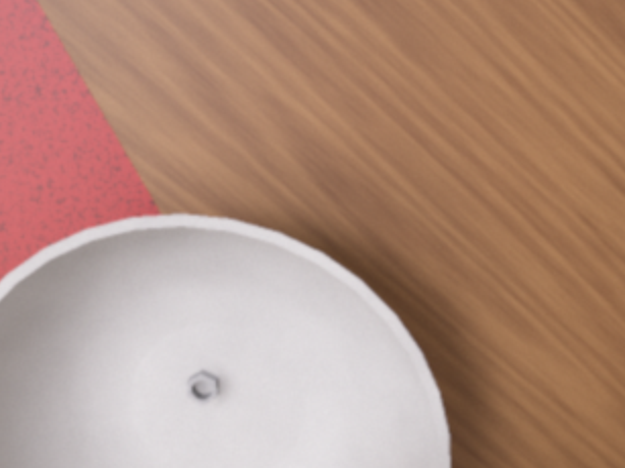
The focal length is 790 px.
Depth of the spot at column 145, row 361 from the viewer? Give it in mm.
It's about 263 millimeters away.

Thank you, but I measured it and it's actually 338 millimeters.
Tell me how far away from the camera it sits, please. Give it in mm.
338 millimeters from the camera.

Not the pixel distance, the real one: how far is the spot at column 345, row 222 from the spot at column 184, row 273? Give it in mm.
68 millimeters

